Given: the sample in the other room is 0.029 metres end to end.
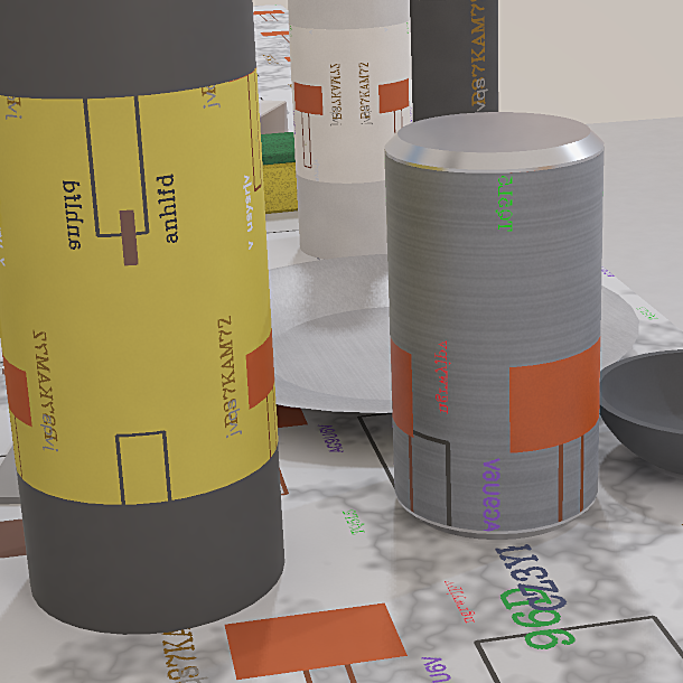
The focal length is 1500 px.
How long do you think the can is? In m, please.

0.132 metres.

